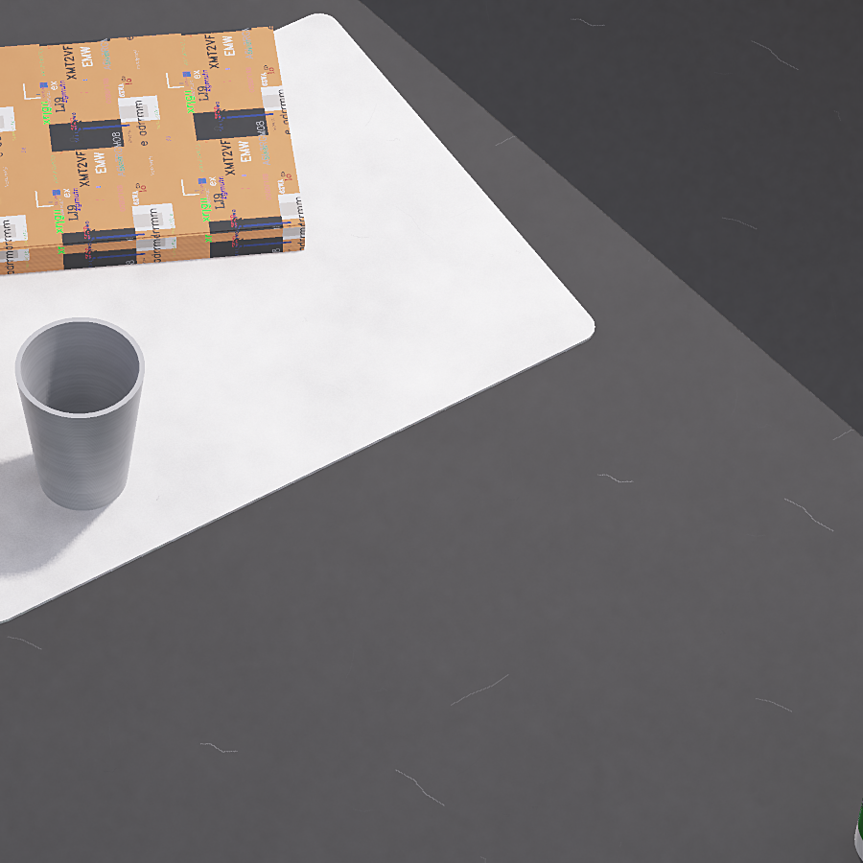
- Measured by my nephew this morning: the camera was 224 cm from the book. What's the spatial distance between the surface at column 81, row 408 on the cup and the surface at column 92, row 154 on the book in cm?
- It comes to 17 cm.
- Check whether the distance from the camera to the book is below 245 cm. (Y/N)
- Y.
